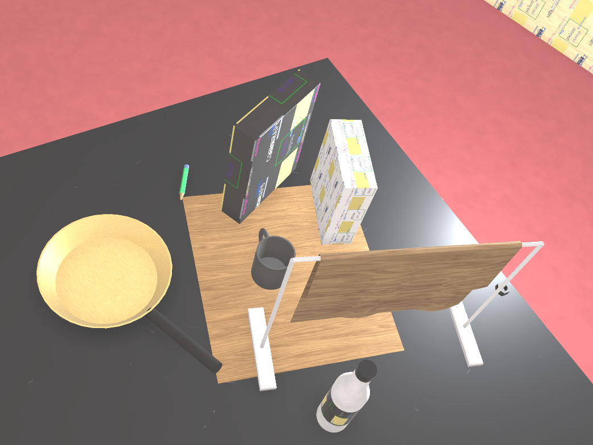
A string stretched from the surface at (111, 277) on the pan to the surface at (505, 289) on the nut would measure 81 cm.
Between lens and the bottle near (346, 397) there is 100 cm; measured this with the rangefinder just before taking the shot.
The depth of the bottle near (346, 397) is 100 cm.
